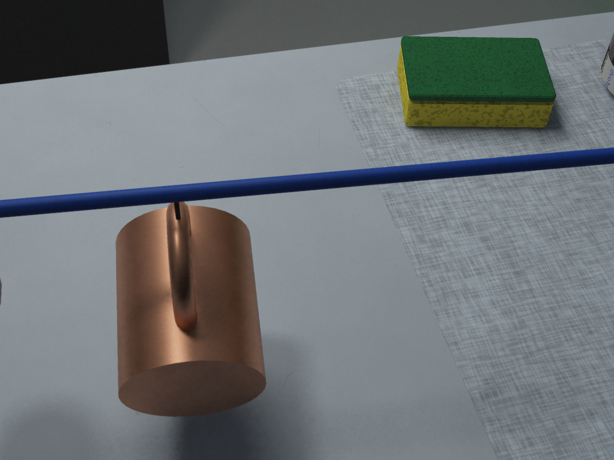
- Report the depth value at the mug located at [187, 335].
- Around 39.3cm.
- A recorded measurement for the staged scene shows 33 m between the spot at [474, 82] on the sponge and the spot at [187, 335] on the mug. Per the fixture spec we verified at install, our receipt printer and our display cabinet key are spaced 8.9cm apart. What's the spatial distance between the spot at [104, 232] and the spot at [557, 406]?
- I'd say 29.8cm.
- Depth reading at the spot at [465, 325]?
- 53.2cm, roughly.
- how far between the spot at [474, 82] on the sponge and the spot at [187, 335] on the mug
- 33 m can't be right. It looks like about 33.1cm.
